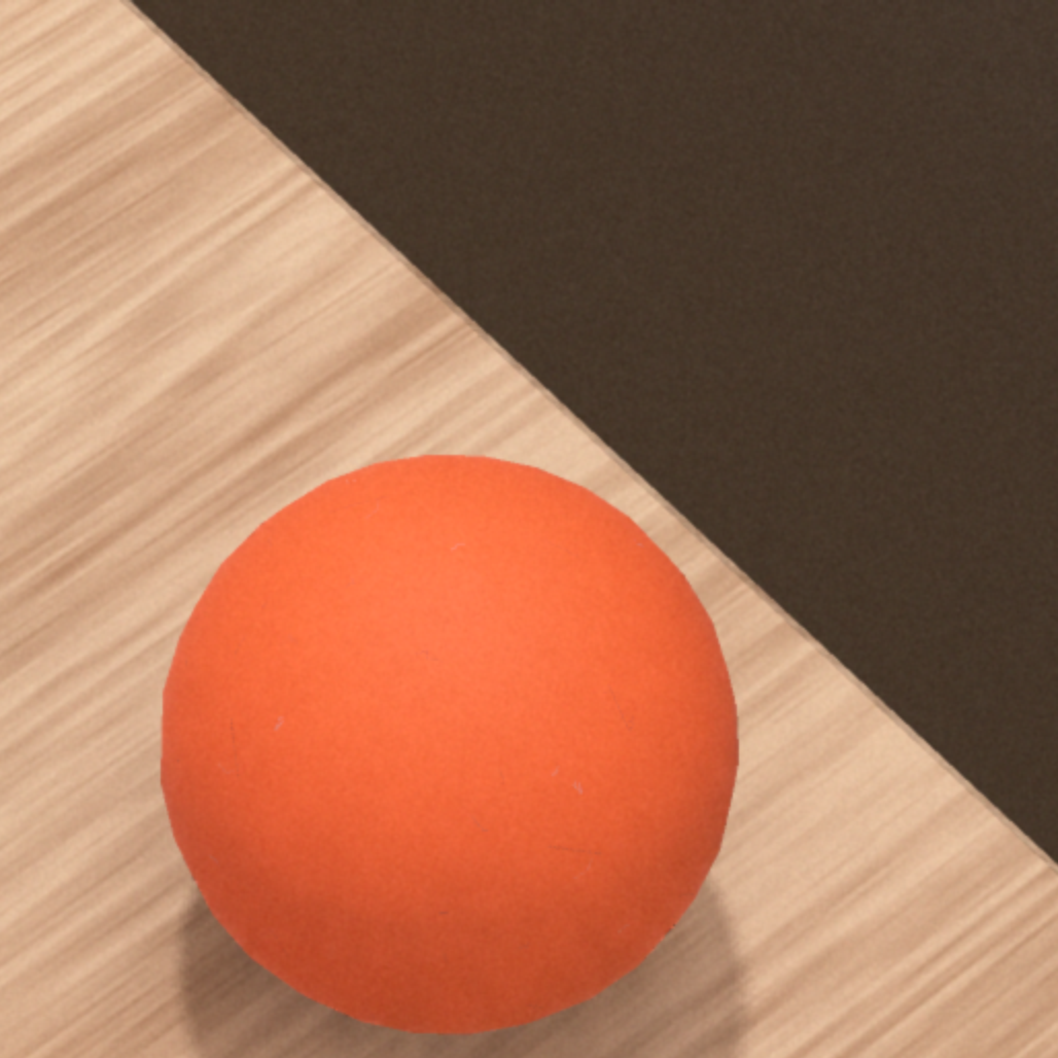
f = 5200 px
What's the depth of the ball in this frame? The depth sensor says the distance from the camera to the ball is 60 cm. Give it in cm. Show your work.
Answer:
Distance = 60.0 cm (from the question)
No estimate is needed, so the answer is 60.0 cm.
